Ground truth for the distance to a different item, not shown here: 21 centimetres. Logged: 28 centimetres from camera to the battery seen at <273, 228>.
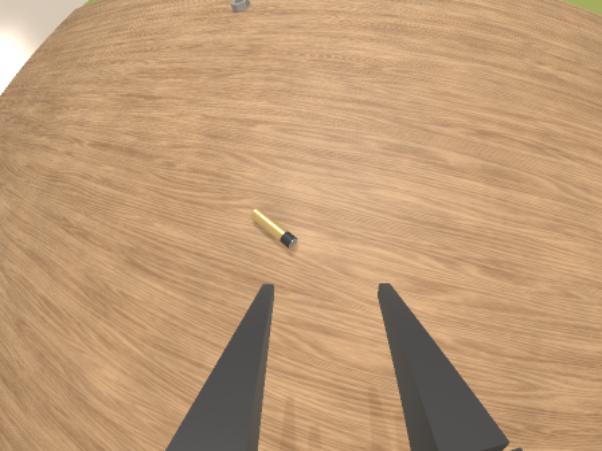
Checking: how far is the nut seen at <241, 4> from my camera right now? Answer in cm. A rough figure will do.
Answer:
45 centimetres
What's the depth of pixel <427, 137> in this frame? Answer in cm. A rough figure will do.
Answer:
30 centimetres
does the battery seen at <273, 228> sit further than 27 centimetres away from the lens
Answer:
yes
